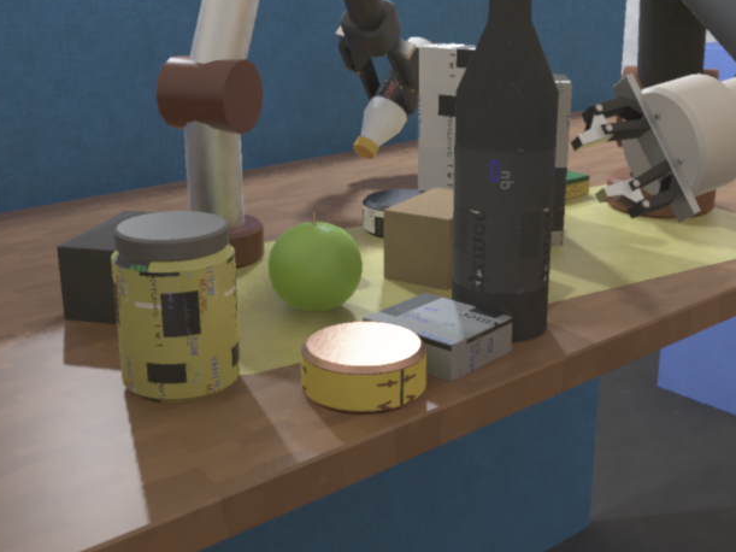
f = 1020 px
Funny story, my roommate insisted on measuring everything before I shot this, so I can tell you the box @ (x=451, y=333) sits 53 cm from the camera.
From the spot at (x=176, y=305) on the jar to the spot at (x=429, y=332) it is 13 cm.
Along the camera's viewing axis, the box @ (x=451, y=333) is 53 cm out.
